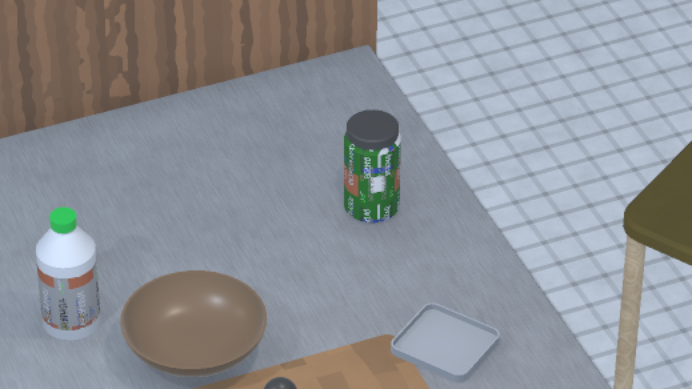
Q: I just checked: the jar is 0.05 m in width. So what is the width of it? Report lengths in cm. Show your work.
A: True span = 5.0 cm (from the question)
So the width is 5.0 cm.
